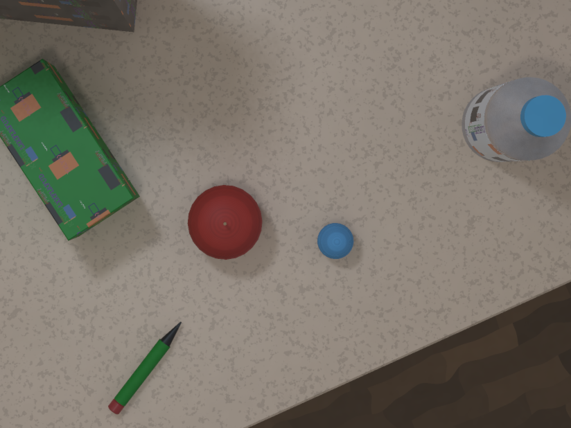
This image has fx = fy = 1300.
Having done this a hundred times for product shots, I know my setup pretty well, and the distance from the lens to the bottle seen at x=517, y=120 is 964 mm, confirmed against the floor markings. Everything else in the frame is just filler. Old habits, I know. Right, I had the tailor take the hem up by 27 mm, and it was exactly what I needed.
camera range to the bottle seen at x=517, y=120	964 mm.
